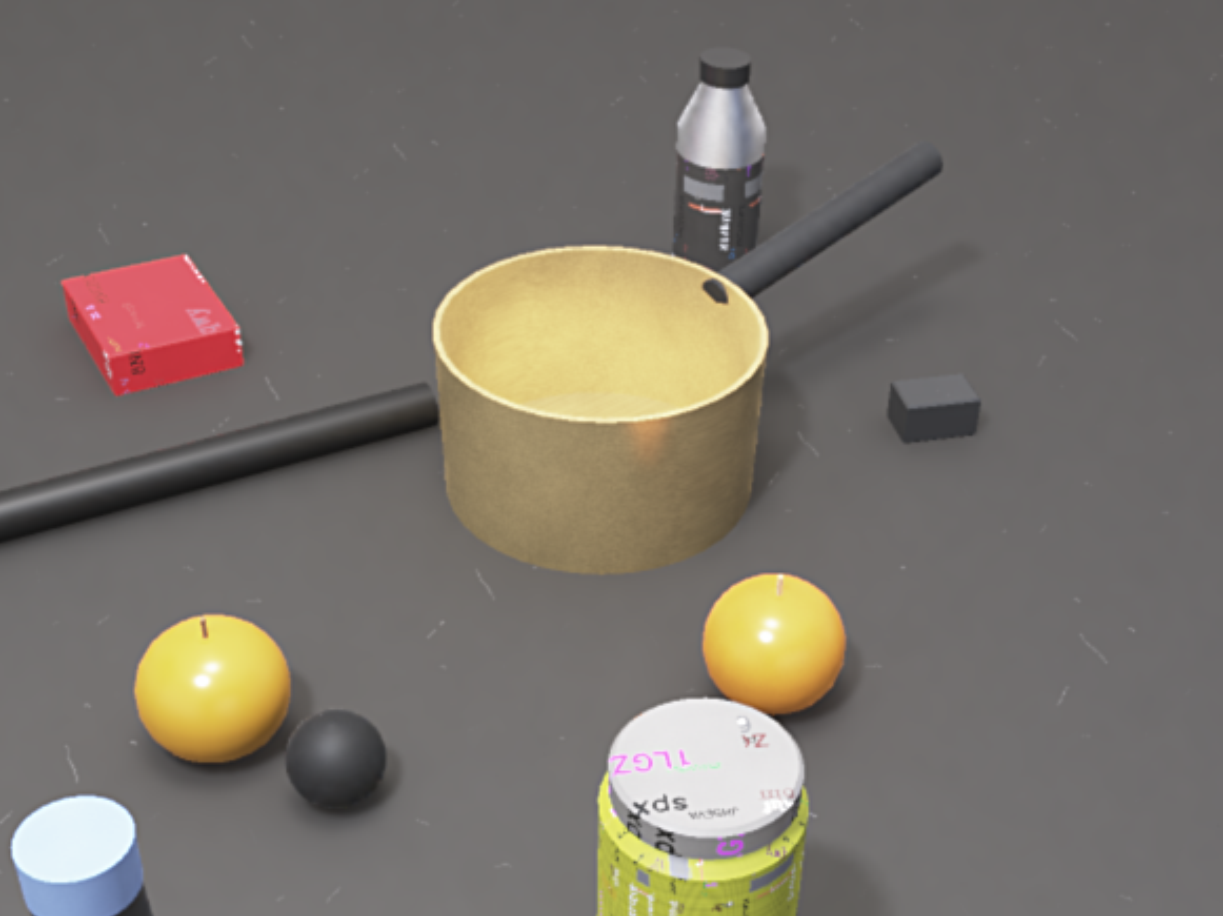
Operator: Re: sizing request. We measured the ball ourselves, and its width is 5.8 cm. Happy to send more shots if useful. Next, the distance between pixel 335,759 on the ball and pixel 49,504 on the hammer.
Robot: Roughly 35.5 cm.
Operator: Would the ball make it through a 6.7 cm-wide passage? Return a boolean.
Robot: True
